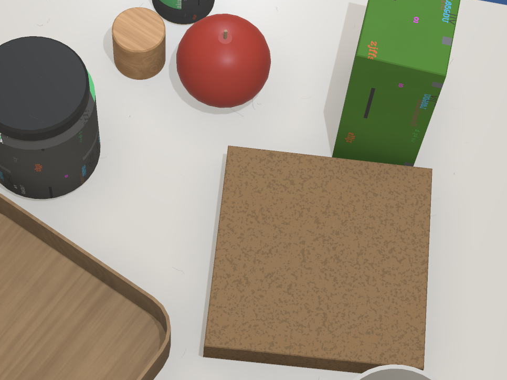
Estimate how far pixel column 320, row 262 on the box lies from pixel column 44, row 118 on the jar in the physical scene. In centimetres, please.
23.2 centimetres

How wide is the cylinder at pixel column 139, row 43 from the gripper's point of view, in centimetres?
4.1 centimetres

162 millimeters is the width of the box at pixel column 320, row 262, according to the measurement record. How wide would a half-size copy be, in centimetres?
8.1 centimetres

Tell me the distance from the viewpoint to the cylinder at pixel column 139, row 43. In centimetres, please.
106.3 centimetres

